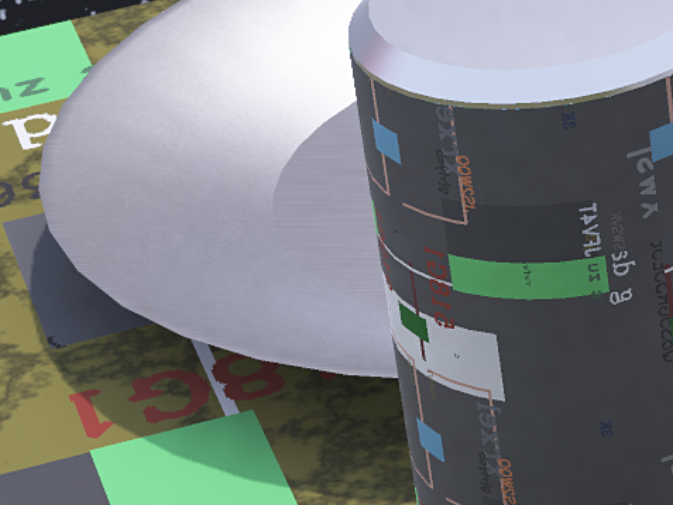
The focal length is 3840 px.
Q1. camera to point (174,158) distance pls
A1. The camera is 839 mm from point (174,158).

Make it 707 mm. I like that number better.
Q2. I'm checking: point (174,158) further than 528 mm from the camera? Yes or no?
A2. yes

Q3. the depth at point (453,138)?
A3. 615 mm.

